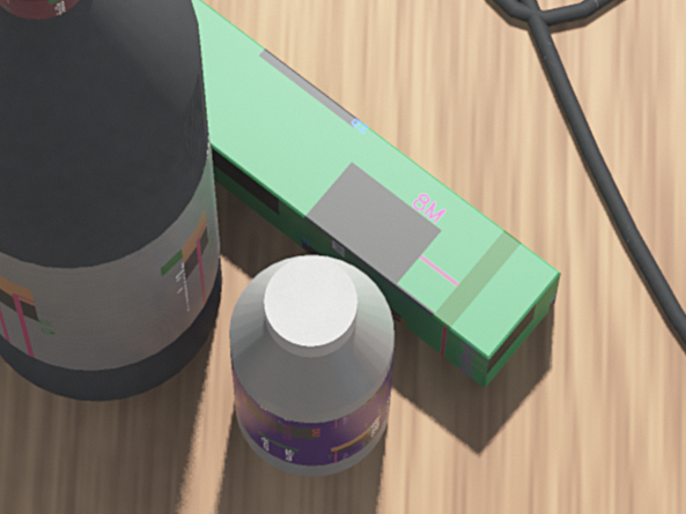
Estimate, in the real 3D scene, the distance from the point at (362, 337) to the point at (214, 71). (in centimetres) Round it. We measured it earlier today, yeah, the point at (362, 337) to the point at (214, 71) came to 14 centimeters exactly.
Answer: 14
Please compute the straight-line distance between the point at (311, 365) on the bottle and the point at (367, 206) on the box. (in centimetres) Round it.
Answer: 10
